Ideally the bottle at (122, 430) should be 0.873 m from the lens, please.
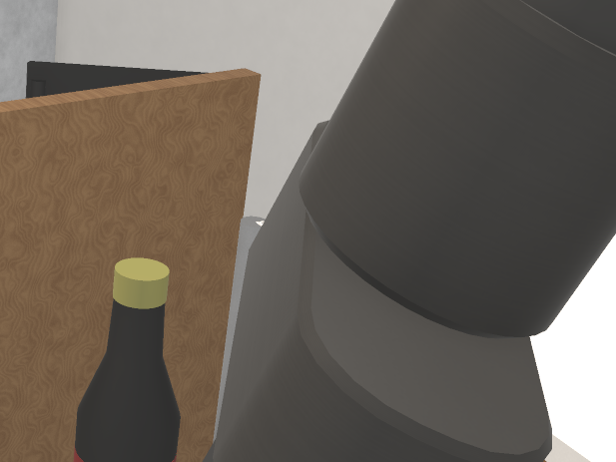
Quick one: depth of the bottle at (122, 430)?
Close to 0.669 m.
